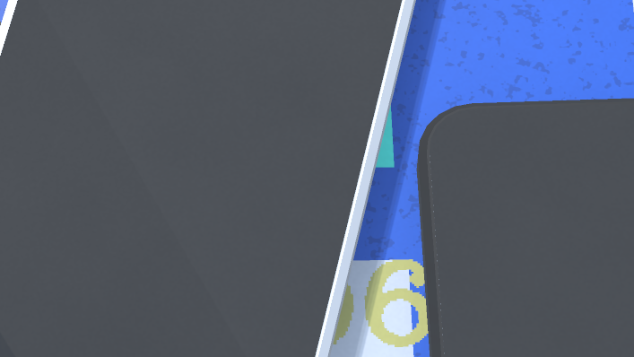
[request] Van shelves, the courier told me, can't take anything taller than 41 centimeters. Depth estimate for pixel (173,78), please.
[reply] 56.1 centimeters
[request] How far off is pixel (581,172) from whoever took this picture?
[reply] 55.4 centimeters
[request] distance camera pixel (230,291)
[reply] 54.1 centimeters
